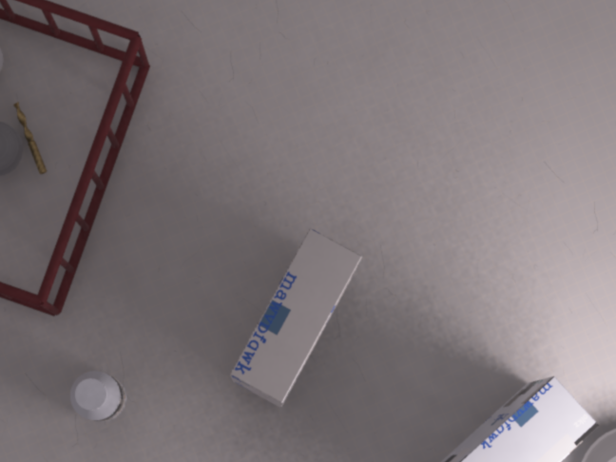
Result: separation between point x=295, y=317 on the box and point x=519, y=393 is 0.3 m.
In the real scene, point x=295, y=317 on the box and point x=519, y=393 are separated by 0.3 m, point to point.
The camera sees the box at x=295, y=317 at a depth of 1.99 m.
